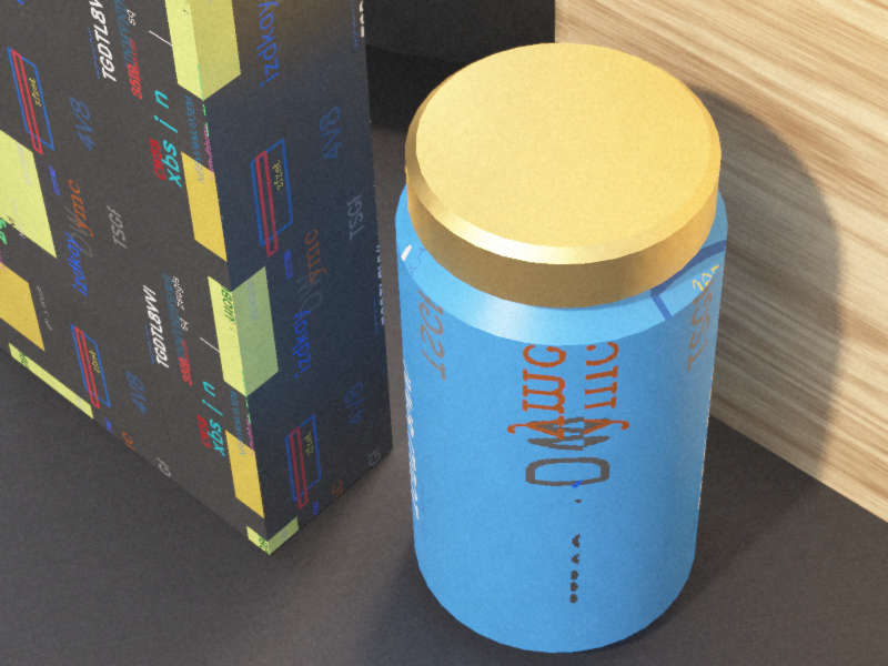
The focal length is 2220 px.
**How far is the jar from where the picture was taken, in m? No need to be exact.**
0.38 meters

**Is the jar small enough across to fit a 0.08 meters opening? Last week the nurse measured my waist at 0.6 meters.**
Yes

